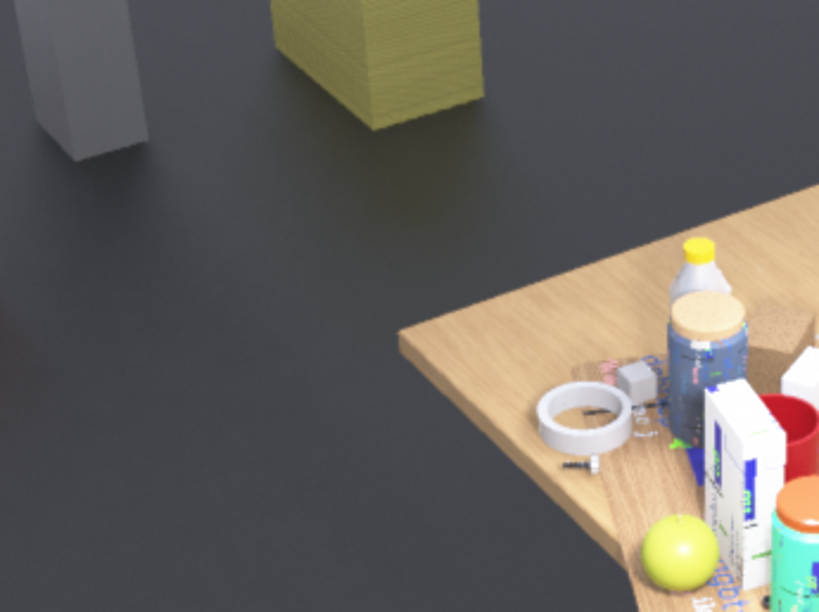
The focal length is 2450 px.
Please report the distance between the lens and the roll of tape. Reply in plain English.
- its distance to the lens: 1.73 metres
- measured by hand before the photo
1.73 metres from the camera.
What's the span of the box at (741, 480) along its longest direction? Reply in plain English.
0.14 metres.
